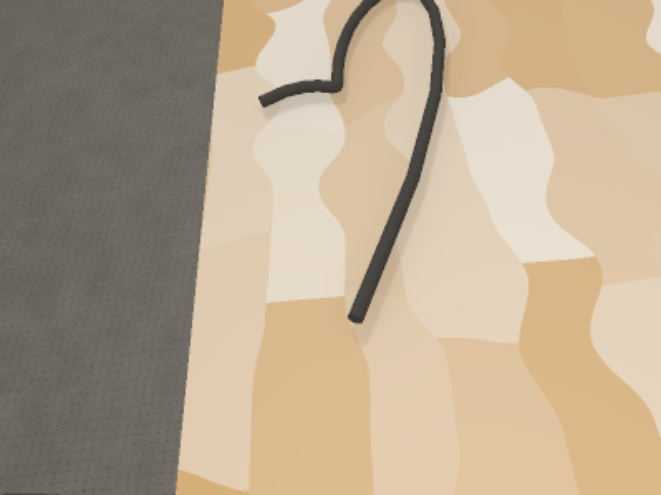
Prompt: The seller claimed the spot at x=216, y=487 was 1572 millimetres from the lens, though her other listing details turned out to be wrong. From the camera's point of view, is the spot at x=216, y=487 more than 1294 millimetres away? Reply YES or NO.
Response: NO

